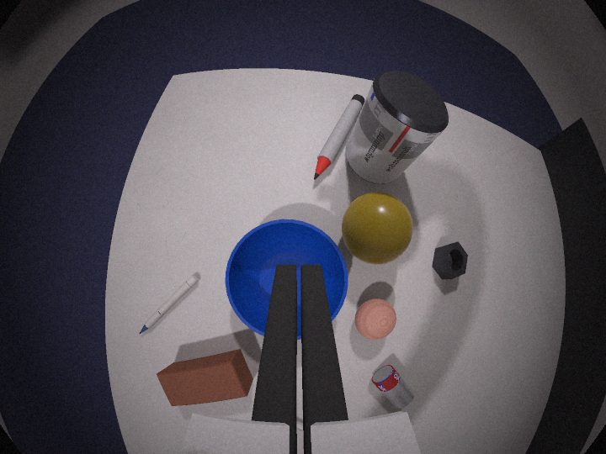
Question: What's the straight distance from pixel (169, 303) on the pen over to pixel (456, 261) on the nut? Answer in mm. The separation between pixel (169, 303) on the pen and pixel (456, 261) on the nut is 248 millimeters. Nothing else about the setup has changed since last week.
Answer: 248

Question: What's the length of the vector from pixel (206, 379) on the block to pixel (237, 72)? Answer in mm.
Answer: 301

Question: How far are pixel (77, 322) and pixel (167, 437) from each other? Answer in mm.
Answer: 1040

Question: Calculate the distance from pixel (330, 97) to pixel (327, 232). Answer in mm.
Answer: 148

